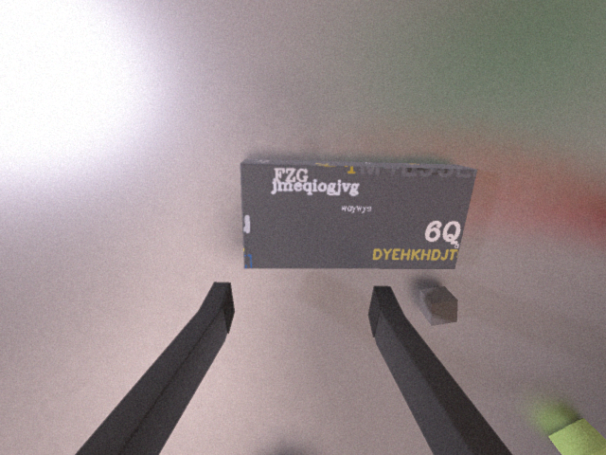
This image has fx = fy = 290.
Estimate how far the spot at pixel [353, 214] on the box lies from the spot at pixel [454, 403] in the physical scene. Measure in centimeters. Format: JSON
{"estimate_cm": 9.8}

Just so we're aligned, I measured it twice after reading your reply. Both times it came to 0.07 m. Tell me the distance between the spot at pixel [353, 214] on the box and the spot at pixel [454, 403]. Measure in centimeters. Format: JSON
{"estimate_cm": 7}

